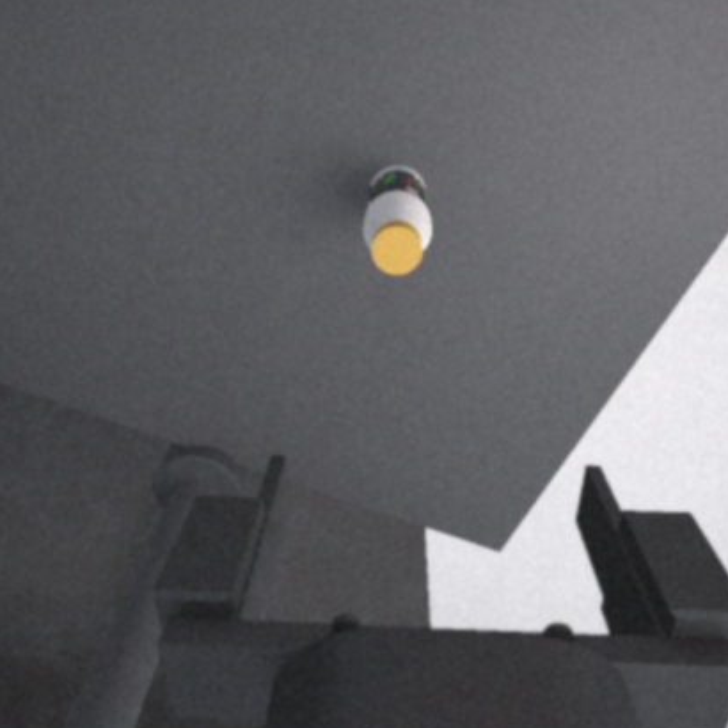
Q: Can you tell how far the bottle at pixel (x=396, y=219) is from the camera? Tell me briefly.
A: Roughly 13.9 inches from the viewpoint.
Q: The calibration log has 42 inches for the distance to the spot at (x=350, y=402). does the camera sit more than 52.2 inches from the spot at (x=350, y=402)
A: no
